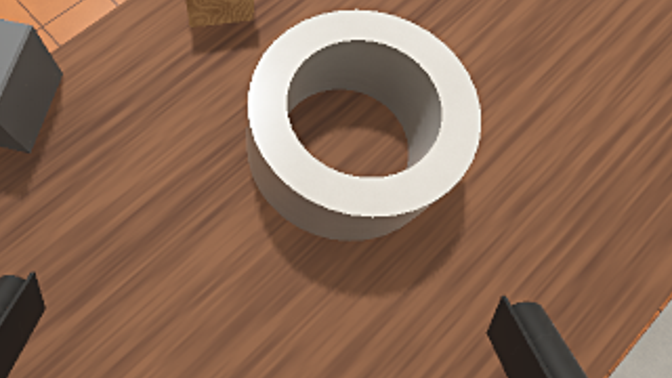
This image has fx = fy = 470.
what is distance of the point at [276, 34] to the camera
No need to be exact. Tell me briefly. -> That's 30 cm.
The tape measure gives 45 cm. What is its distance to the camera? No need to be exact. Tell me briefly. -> It's 45 cm.
